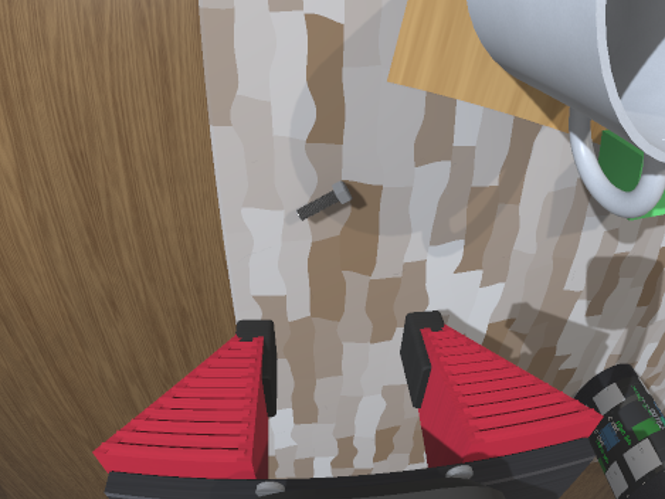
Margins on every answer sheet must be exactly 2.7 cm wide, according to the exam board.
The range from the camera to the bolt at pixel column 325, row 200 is 19 cm.
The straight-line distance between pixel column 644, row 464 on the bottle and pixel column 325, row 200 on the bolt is 28 cm.
